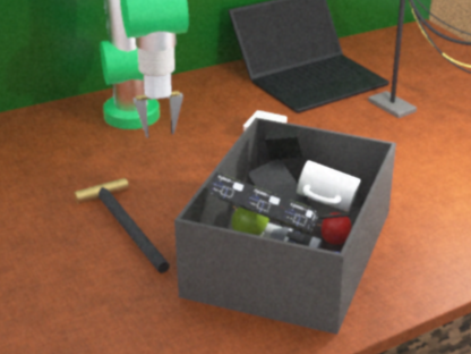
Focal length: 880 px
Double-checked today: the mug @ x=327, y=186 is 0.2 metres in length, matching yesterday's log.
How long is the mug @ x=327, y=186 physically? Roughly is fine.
No need to estimate: it's 0.2 metres.
